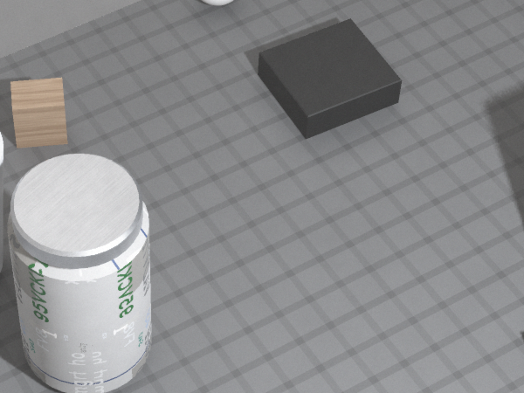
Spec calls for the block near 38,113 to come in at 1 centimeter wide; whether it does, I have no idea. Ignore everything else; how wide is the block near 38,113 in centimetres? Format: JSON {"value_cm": 3.4}
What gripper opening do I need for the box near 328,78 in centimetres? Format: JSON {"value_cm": 8}
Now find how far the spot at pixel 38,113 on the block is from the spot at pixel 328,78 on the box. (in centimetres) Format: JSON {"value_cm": 20.3}
